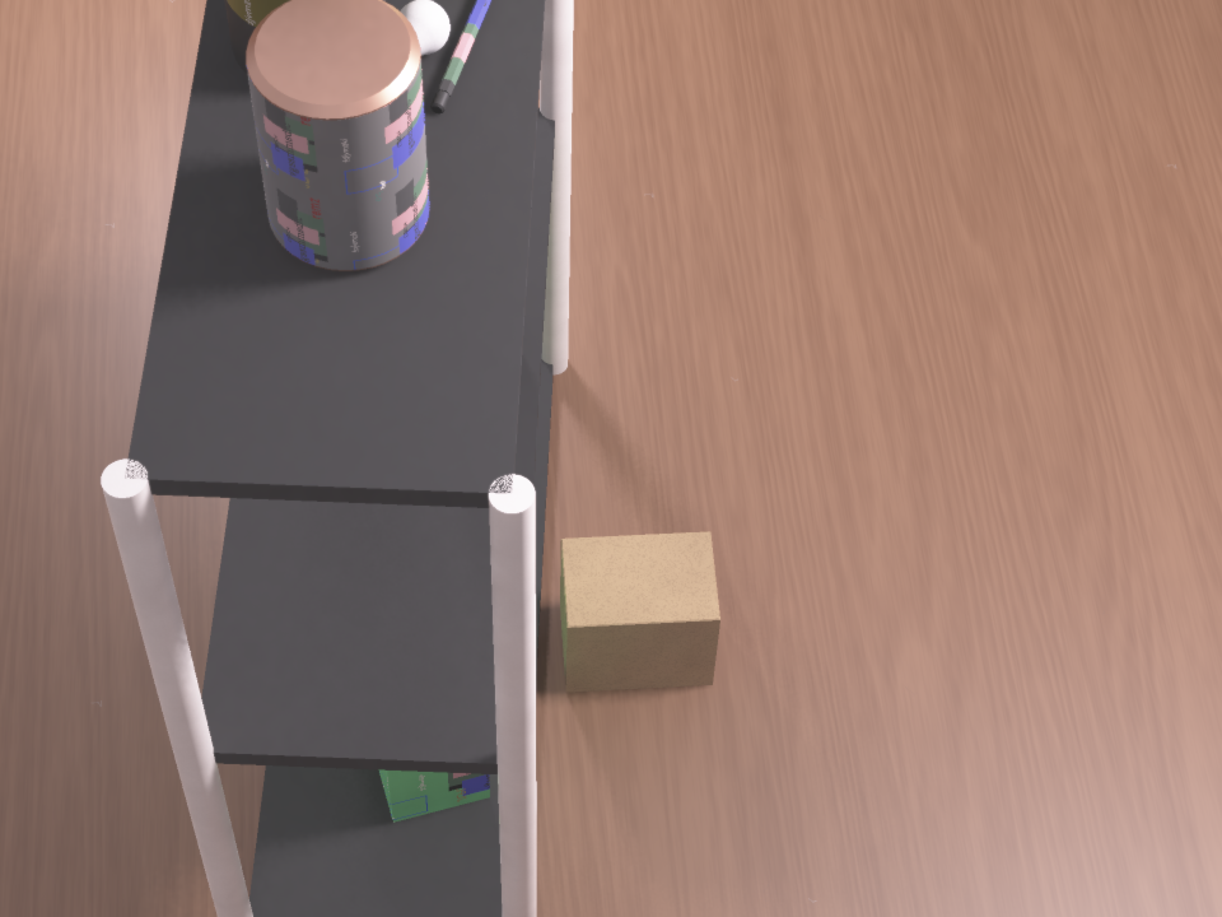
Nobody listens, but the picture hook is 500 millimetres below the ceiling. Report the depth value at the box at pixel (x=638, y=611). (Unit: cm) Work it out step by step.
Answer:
Real size ≈ 9.7 cm
Edges: (562, 615), (718, 607)
Size in pixels = √((718 − 562)² + (615 − 607)²) = 156 px
Focal length ≈ 2460 px
Distance from the camera = focal length × real size / size in pixels = 2460 × 9.7 / 156 = 153.0 cm
